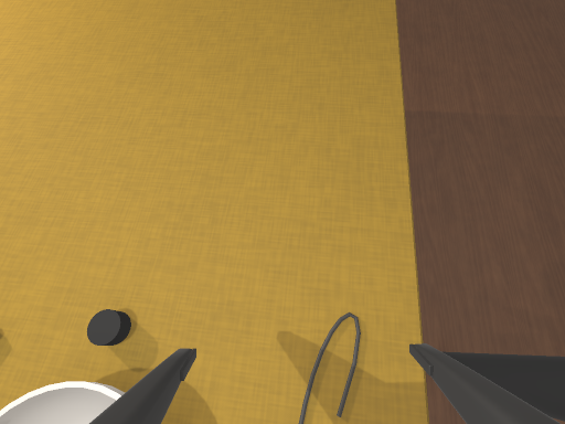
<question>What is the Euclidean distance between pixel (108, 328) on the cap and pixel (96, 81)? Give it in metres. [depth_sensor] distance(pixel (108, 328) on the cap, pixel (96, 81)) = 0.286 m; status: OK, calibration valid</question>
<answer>0.286 m.</answer>
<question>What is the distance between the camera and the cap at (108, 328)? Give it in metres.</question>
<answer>0.208 m.</answer>
